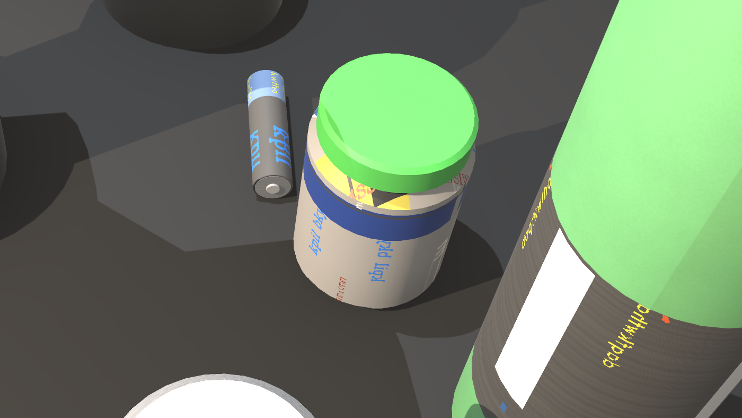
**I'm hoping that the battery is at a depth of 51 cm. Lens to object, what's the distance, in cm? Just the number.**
50.5

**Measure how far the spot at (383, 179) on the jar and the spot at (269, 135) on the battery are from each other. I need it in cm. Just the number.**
11.6

